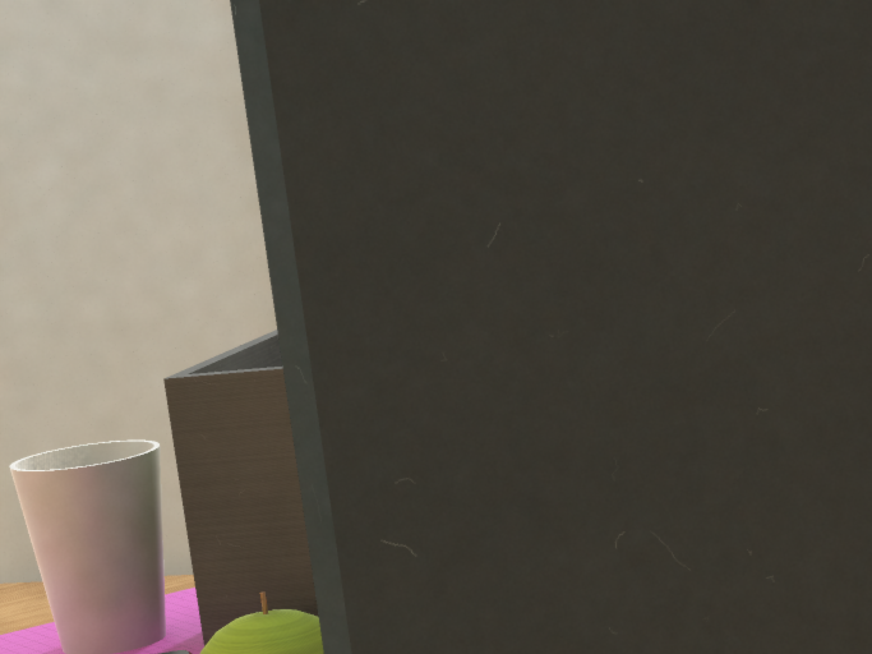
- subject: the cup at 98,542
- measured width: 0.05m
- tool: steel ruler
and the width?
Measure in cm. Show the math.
Real span = 5.0 cm (as stated)
No estimate is needed, so the answer is 5.0 cm.
